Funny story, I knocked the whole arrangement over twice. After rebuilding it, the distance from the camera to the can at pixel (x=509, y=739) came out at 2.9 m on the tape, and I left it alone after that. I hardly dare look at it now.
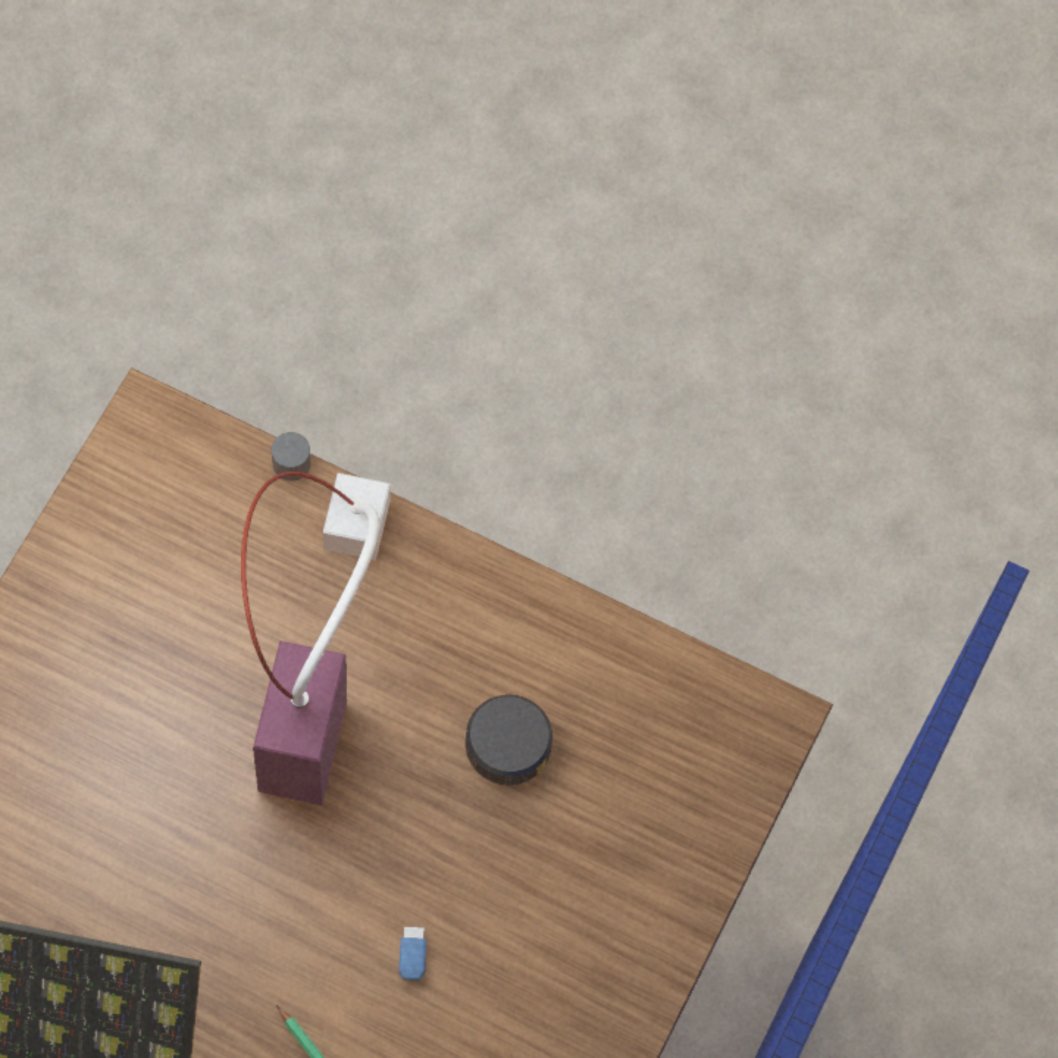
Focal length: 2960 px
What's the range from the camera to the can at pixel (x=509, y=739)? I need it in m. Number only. 2.9
